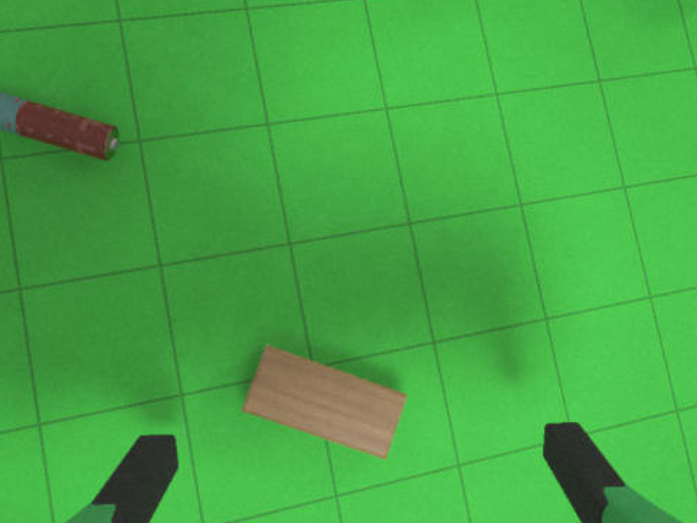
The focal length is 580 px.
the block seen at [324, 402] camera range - 16.7 cm
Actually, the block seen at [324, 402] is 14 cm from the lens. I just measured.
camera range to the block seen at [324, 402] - 14 cm
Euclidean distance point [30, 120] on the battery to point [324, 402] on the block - 9.6 cm
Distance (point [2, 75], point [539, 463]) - 16.9 cm
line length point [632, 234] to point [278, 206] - 10.1 cm
